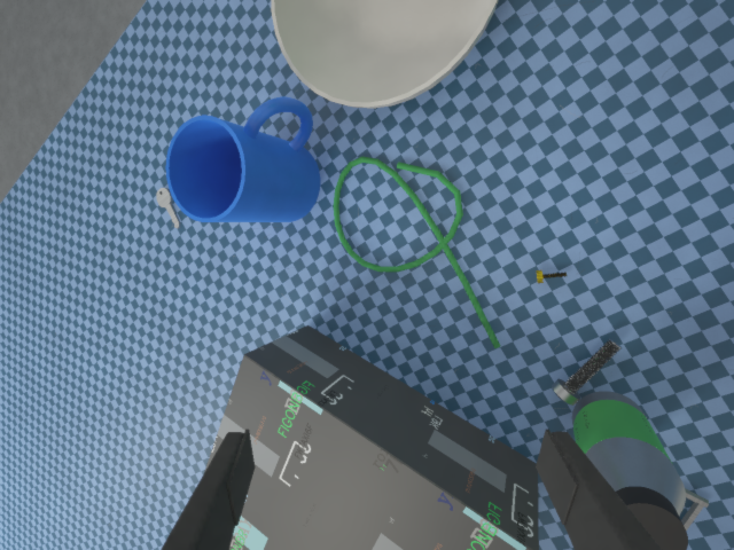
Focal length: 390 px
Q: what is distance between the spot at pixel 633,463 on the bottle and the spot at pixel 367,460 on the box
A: Around 15.2 centimetres.
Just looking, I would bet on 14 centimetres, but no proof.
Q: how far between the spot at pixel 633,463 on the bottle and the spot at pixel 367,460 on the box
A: About 15.2 centimetres apart.
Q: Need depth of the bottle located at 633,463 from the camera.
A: About 20.5 centimetres from the camera.
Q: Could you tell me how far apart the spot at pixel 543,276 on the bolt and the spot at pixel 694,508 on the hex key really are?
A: I'd say 18.6 centimetres.
